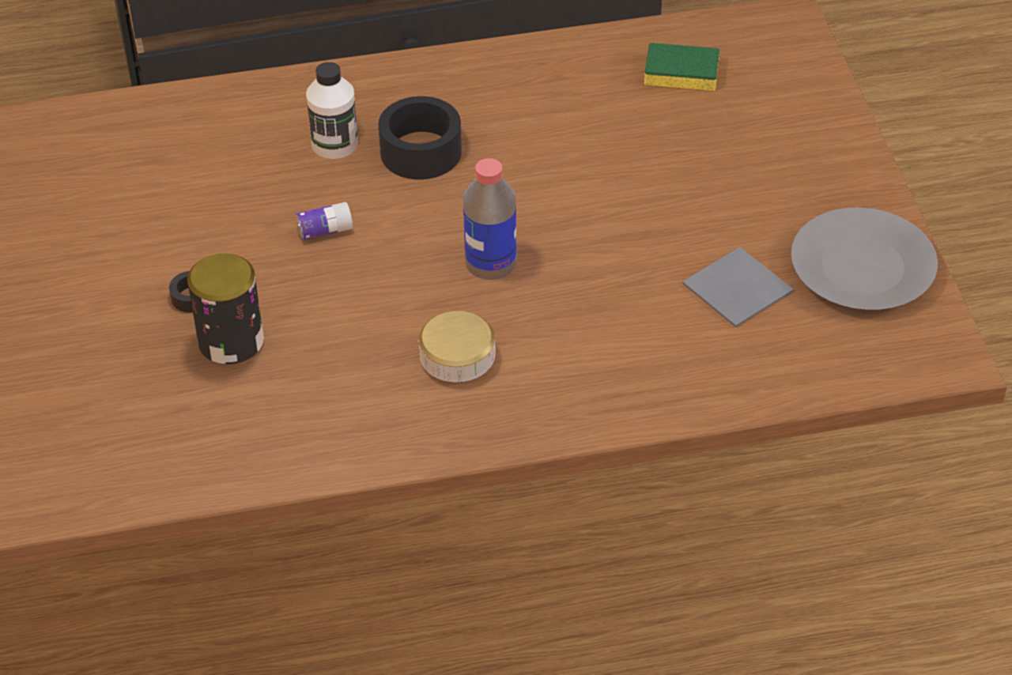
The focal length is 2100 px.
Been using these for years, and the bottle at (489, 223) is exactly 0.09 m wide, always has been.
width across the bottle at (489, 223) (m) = 0.09
